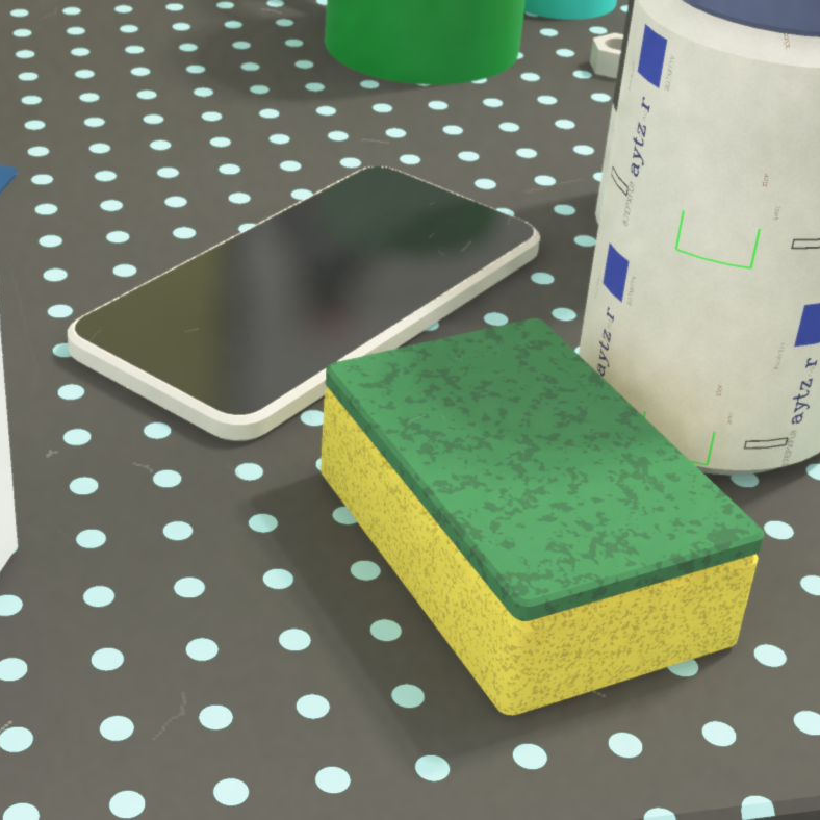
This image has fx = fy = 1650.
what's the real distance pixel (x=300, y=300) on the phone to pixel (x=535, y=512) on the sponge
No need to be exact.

14 centimetres

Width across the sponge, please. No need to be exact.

7 centimetres

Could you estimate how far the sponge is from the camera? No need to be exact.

36 centimetres

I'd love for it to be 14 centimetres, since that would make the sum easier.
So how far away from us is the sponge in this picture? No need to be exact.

36 centimetres

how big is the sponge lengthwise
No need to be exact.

10 centimetres

